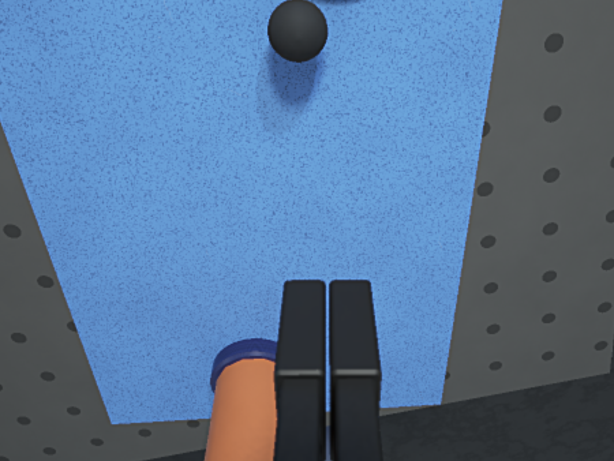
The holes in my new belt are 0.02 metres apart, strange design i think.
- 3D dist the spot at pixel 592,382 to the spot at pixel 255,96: 1.73 metres
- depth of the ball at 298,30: 0.32 metres
